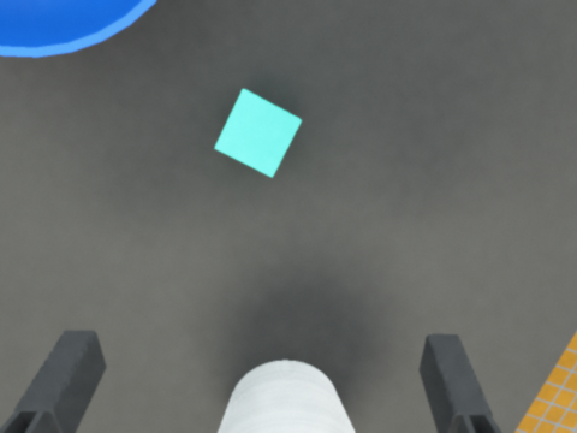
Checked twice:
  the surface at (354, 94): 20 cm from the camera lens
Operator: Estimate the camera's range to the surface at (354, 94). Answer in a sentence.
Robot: No need to estimate: it's 20 cm.
